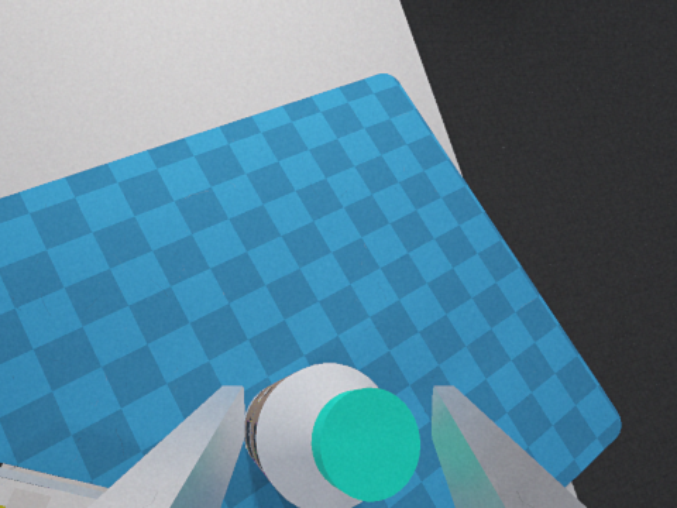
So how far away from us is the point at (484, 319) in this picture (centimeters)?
34.1 centimeters
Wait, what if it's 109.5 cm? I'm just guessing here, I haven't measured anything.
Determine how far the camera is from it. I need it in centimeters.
34.1 centimeters
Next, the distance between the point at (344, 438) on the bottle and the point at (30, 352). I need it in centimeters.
22.4 centimeters
